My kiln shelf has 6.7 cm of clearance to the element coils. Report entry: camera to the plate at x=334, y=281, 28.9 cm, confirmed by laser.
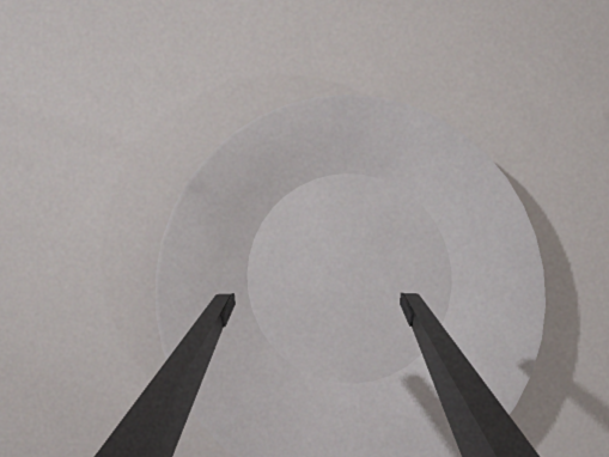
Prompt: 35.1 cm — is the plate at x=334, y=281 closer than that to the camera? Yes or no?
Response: Yes

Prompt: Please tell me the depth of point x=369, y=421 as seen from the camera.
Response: 26.6 cm.

